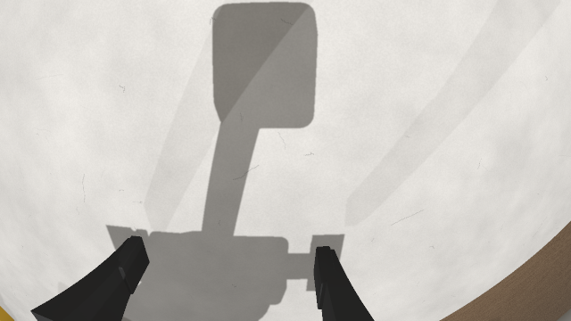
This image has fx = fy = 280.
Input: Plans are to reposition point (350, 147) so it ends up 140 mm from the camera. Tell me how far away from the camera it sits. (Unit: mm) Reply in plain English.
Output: In camera coordinates, point (350, 147) has a depth of 120 mm.
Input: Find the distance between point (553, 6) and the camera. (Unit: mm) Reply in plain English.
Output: The range from the camera to point (553, 6) is 88 mm.
